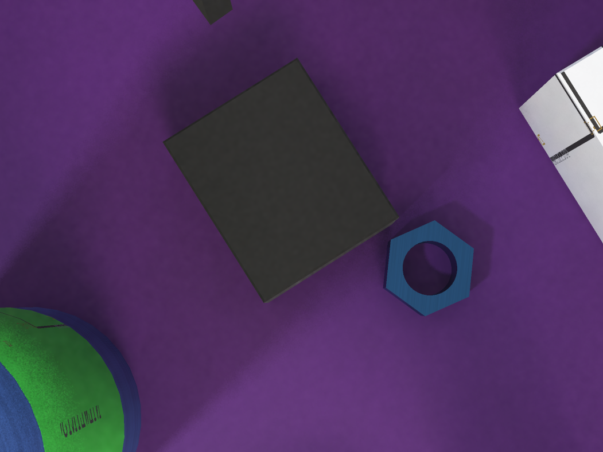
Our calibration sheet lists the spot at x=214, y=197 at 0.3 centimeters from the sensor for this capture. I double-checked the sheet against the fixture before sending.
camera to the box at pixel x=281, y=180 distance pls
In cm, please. about 39.9 centimeters
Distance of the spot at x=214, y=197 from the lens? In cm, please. It looks closer to 39.8 centimeters, so I'd double-check that 0.3 centimeters.
